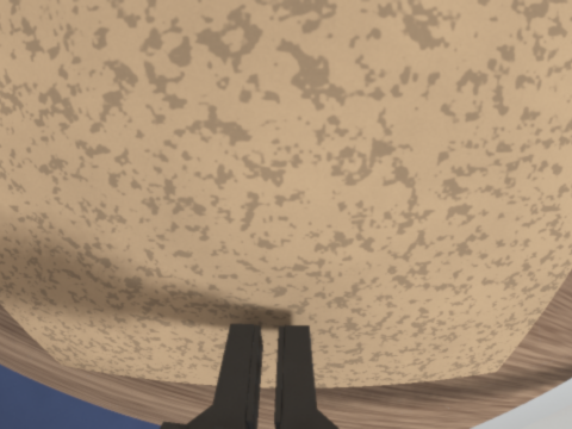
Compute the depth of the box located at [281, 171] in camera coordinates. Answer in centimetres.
8.6 centimetres
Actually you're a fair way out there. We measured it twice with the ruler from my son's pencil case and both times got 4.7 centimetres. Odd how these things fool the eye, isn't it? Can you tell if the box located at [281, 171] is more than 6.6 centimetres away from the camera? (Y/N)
N
